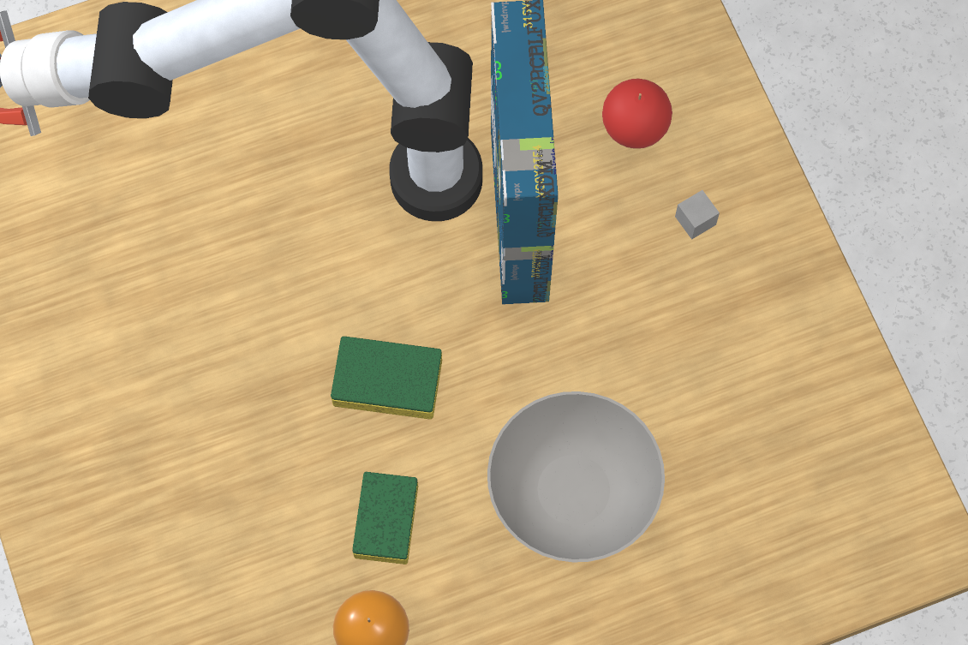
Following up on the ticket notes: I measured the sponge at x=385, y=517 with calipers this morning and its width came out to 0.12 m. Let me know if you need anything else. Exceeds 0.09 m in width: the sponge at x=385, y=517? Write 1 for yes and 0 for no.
1
